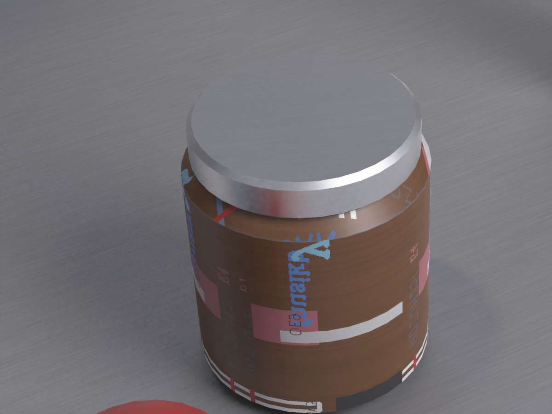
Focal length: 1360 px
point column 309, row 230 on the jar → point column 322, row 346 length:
50 mm
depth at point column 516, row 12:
706 mm
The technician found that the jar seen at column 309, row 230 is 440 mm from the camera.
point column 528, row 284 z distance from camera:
546 mm
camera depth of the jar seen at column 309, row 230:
440 mm
